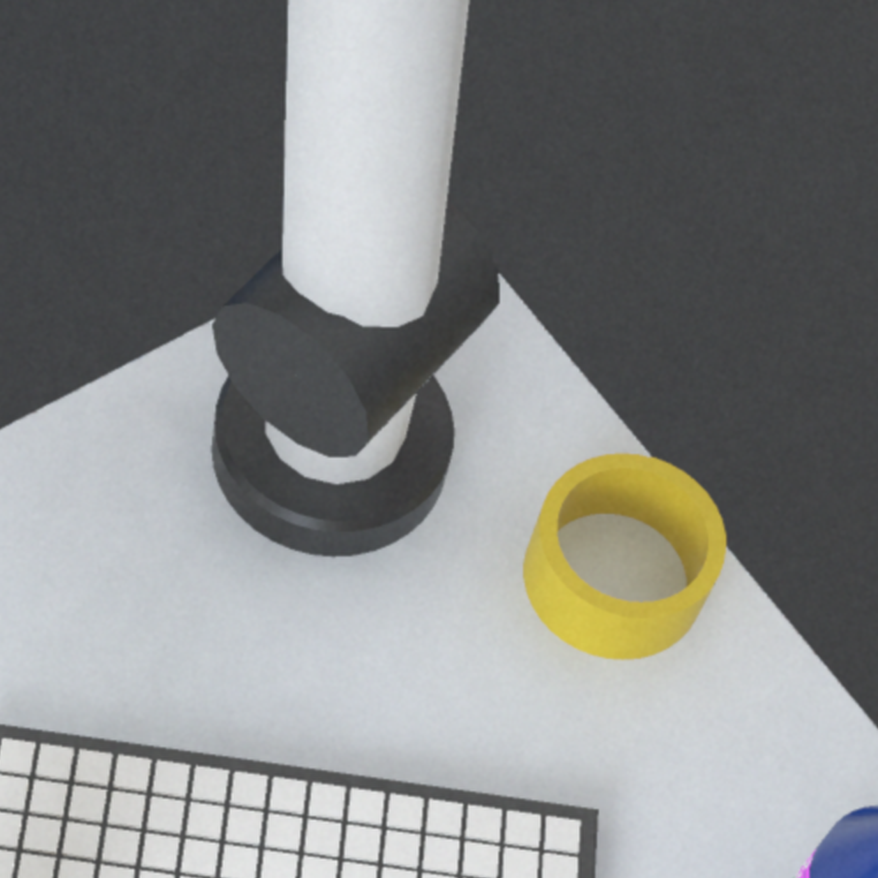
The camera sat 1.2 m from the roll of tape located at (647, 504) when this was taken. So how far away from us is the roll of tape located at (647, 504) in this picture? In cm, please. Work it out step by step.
Depth = 120.0 cm (your figure)
So the depth is 120.0 cm.
